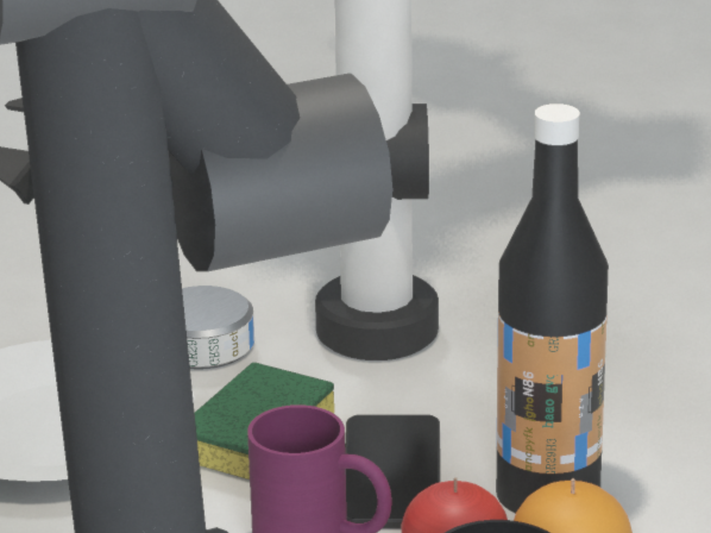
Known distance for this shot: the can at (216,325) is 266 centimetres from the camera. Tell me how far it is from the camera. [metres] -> 2.66
